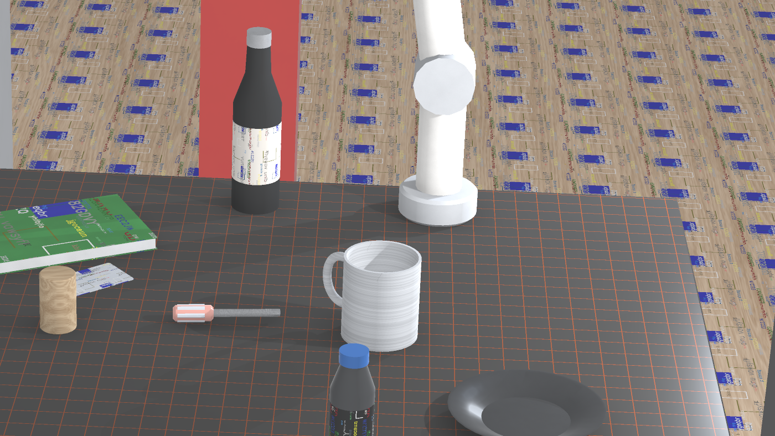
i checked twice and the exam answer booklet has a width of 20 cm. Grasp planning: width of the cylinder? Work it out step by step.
Distance from the camera ≈ 280.2 cm
Edges: (39, 300), (76, 300)
Apparent size = 76 - 39 = 37 px
Focal length ≈ 2520 px
Actual size = distance from the camera * apparent size / focal length = 280.2 * 37 / 2520 = 4.1 cm
